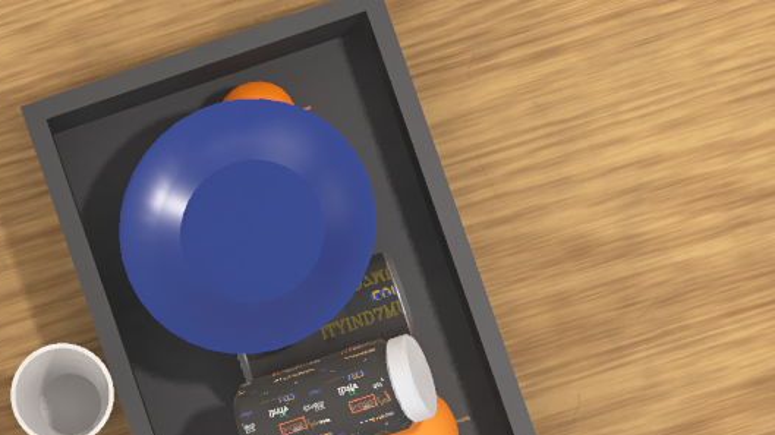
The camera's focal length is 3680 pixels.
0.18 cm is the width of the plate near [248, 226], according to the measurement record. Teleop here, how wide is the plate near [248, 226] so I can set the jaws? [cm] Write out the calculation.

0.18 cm can't be right, so I'll go by the picture.
Distance from the camera: about 250.4 cm
Opposite edges: (120, 225), (375, 225)
Size in pixels = 375 - 120 = 255 px
Real size = distance from the camera * size in pixels / focal length = 250.4 * 255 / 3680 = 17.4 cm
